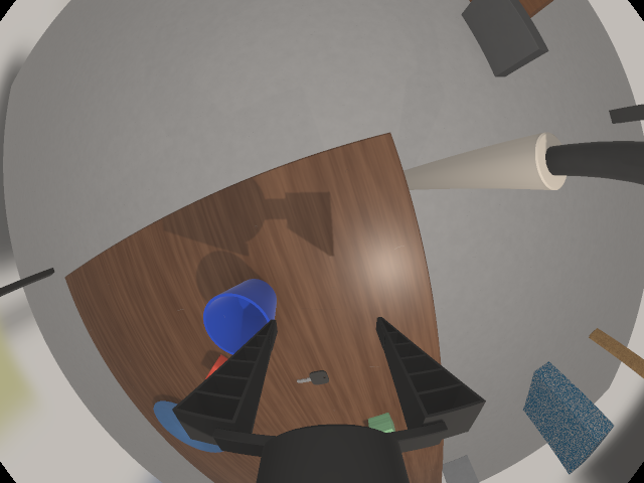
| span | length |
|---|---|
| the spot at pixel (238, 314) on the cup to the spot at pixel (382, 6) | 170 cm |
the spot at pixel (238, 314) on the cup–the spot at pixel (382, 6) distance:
170 cm
